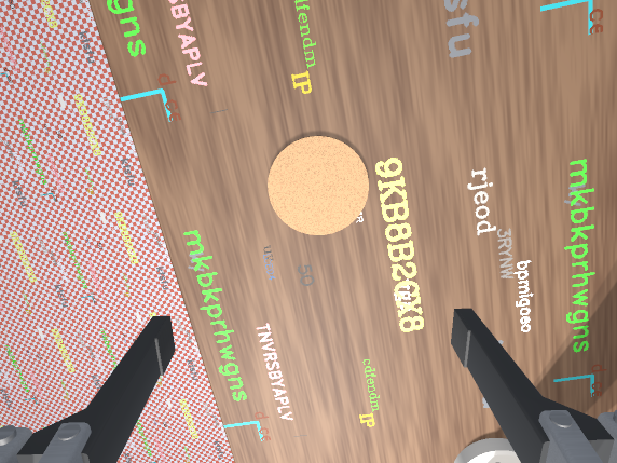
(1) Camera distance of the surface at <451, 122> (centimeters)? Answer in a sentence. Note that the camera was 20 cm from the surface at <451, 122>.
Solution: The distance between the lens and the surface at <451, 122> is 20 cm.
